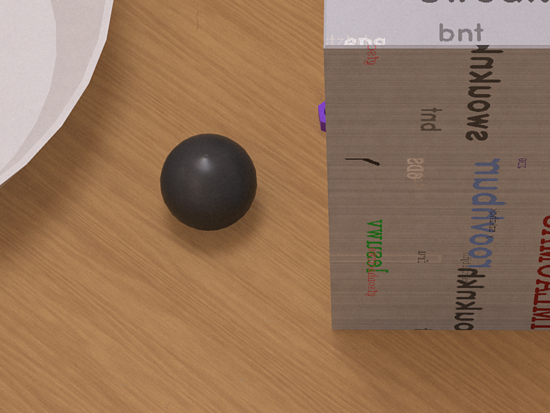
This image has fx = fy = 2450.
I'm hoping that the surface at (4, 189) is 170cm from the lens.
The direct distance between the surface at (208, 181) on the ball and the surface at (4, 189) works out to 9.1cm.
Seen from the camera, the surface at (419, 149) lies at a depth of 81.1cm.
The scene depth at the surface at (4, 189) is 95.7cm.
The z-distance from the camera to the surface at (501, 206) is 84cm.
